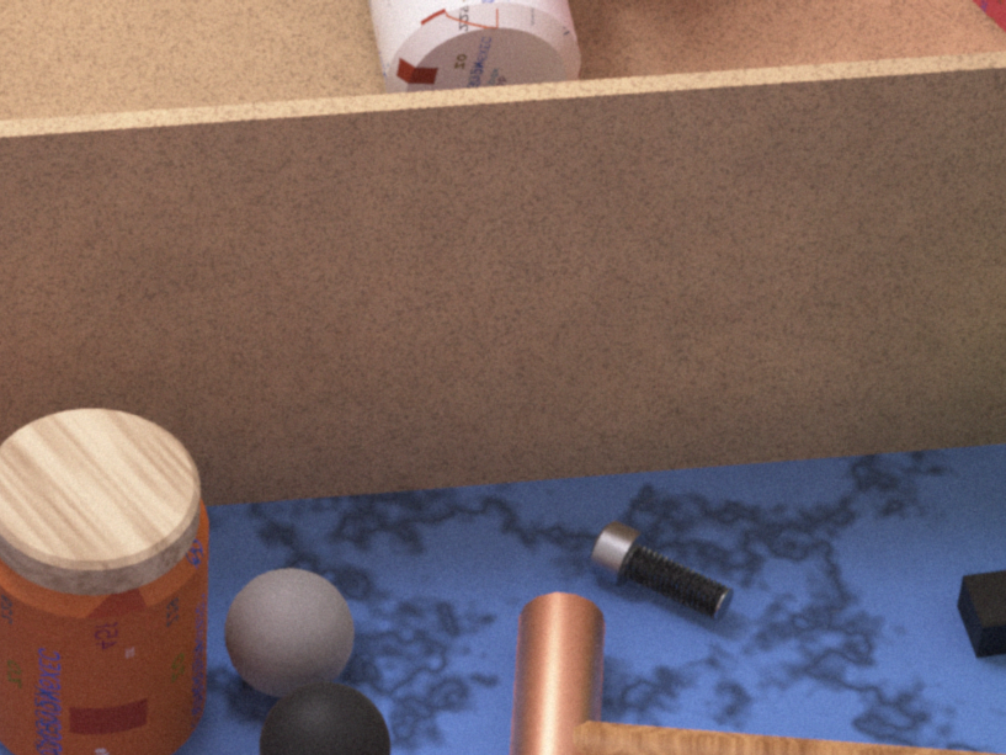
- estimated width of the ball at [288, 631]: 0.04m
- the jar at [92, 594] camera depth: 1.39m
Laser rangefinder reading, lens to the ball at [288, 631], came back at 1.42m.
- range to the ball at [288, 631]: 1.42m
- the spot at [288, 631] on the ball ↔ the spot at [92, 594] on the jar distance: 0.08m
